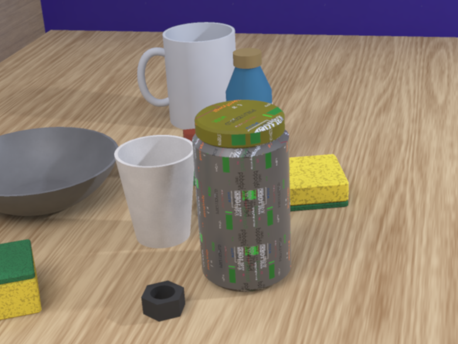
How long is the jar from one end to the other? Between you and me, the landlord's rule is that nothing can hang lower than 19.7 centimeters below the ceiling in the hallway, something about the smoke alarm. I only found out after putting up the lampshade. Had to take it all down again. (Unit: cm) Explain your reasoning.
Depth ≈ 69.5 cm
Edges: (239, 100), (244, 291)
Apparent size = sqrt((244 - 239)^2 + (291 - 100)^2) = 191 px
Focal length ≈ 820 px
True size = depth * apparent size / focal length = 69.5 * 191 / 820 = 16.2 cm
